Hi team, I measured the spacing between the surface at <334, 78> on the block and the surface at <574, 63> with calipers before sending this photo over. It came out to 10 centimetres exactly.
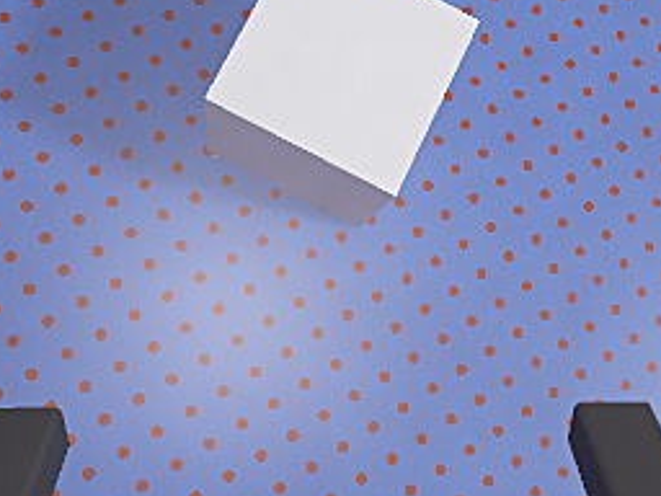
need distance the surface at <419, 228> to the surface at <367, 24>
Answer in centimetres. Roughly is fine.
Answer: It comes to 7 centimetres.
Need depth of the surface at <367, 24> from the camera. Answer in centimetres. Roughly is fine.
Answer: 20 centimetres from the camera.
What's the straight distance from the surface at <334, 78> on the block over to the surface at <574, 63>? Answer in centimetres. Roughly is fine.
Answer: I'll go with the given 10 centimetres.
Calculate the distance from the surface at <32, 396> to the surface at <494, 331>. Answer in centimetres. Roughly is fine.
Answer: I get 13 centimetres.
